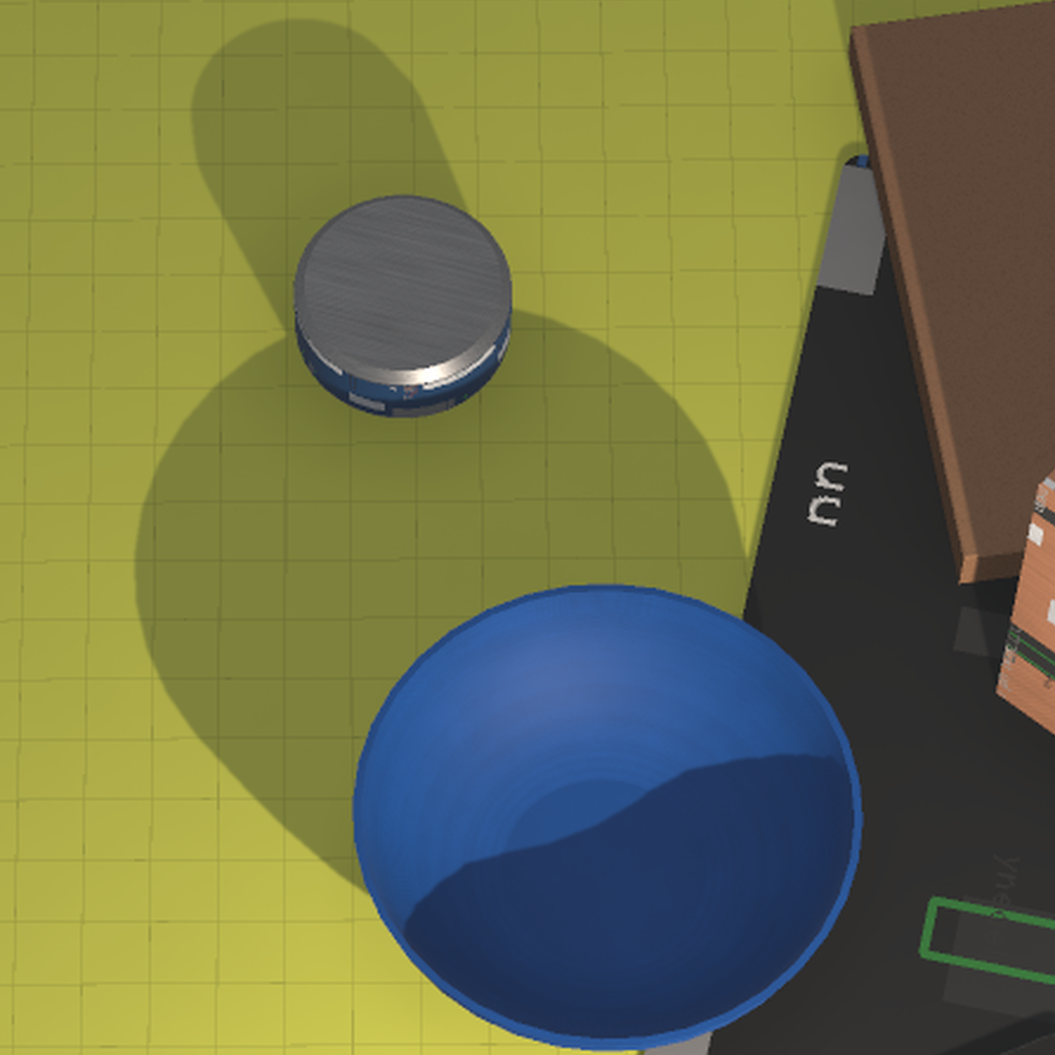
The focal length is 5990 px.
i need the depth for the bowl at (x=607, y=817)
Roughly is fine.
Roughly 227cm.
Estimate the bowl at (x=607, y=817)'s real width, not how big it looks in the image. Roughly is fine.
Roughly 18cm.
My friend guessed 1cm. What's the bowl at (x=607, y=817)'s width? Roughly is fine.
Roughly 18cm.
